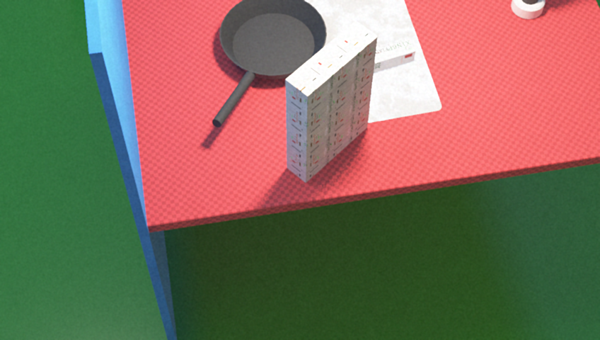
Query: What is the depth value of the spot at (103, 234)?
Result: 2.7 m
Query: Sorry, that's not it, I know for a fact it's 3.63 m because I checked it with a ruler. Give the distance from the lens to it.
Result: 3.63 m
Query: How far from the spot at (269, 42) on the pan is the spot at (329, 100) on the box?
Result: 0.56 m
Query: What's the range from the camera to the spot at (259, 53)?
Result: 3.01 m
